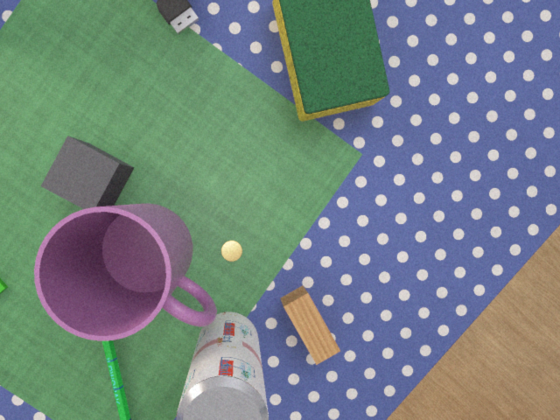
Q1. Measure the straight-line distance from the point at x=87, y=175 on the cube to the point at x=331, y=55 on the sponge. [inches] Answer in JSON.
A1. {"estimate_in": 8.4}

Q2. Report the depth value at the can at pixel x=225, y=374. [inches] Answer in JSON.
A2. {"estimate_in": 8.9}

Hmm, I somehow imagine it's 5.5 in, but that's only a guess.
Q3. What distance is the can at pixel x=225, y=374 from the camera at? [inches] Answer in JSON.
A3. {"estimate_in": 8.9}

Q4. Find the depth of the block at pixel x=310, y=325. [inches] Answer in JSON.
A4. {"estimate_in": 13.1}

